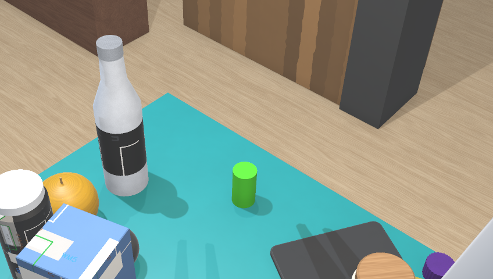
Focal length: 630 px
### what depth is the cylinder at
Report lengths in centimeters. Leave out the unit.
82.3

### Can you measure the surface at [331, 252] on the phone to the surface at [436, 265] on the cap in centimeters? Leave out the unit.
12.9

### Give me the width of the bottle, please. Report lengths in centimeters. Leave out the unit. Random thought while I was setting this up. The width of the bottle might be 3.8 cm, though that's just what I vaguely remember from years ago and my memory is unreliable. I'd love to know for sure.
5.8

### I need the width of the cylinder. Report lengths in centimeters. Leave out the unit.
3.1

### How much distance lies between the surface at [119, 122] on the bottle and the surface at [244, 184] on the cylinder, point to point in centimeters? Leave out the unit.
18

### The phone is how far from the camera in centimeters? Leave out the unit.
79.4

